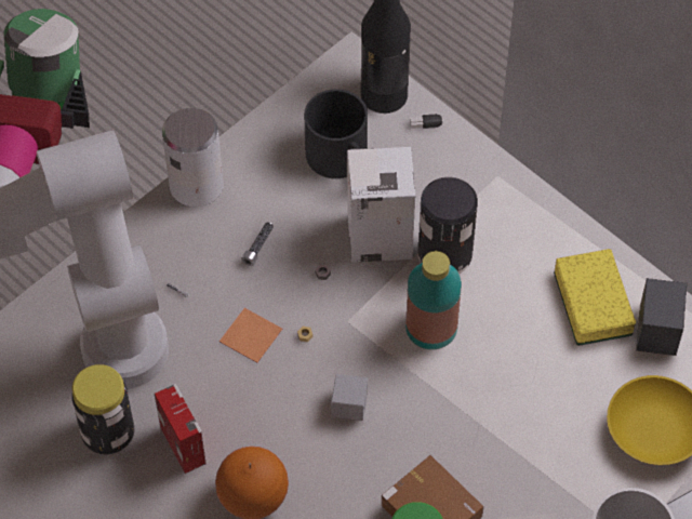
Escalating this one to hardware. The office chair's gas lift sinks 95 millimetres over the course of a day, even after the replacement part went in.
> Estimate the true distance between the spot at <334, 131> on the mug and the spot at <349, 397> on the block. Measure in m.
0.39
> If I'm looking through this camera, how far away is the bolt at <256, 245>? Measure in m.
2.32
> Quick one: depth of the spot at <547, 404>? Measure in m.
2.22
